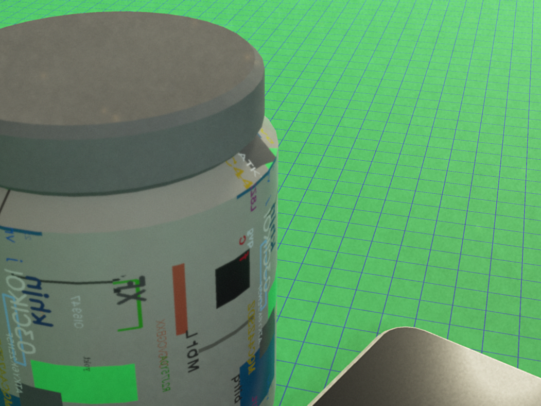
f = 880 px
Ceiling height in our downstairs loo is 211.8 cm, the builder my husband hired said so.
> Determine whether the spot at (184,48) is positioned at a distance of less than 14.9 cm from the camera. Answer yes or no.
no
